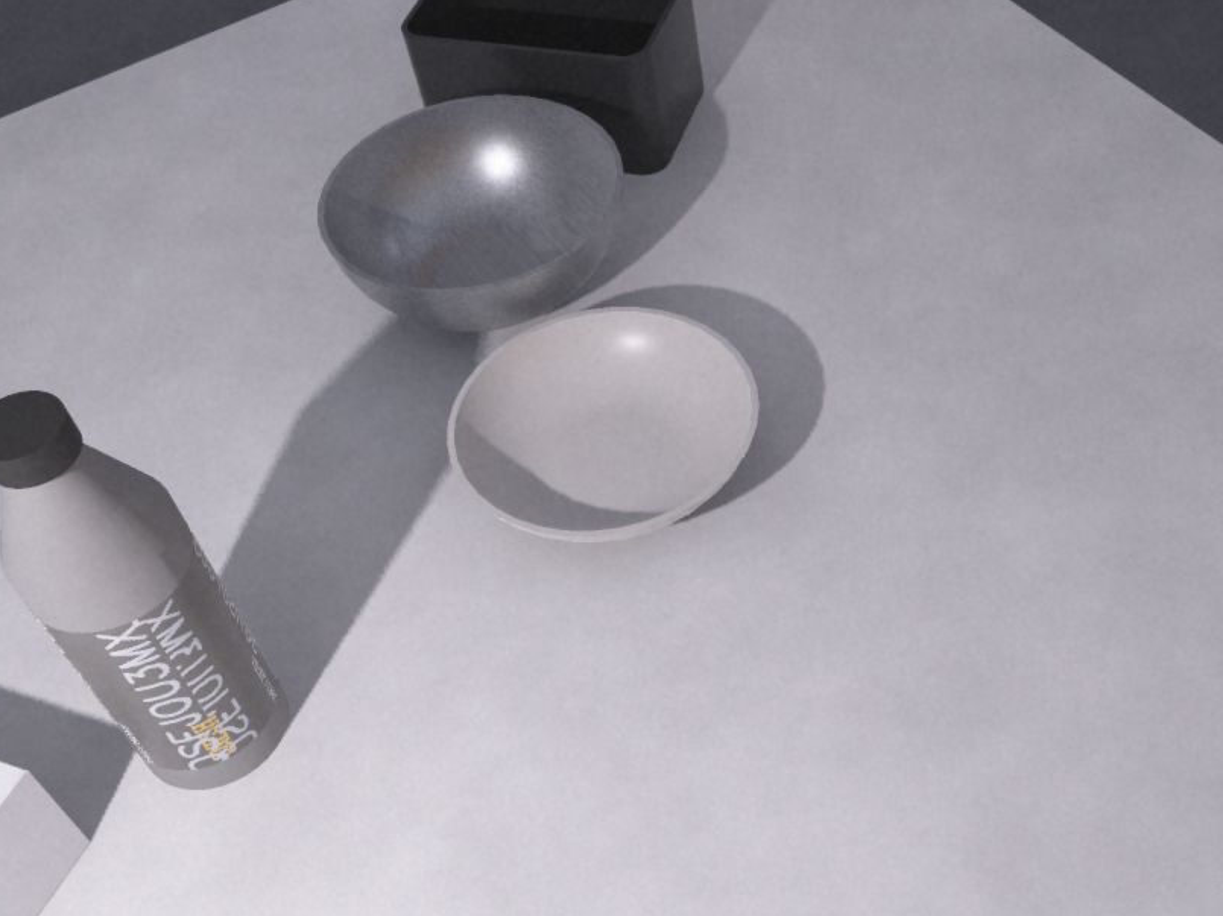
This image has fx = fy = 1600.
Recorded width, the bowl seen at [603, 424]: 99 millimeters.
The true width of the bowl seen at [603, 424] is 99 millimeters.
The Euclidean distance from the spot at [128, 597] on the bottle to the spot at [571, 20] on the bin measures 346 millimeters.
